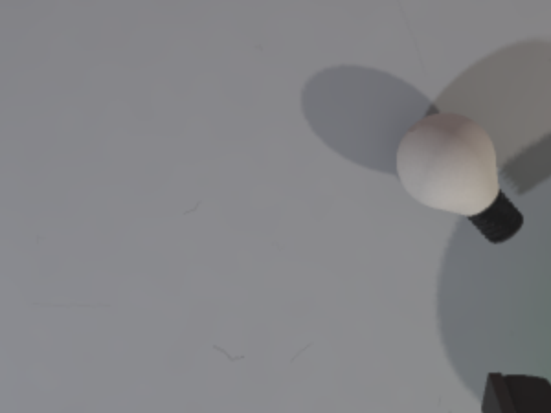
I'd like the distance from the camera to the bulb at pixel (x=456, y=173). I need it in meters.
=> about 0.215 meters
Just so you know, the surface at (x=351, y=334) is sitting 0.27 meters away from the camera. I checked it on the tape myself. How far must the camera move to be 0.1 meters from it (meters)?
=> 0.17 meters
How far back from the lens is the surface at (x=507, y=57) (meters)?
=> about 0.239 meters
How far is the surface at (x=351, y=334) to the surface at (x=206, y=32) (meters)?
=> about 0.12 meters
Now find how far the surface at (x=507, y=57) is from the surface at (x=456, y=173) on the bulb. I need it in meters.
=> about 0.049 meters
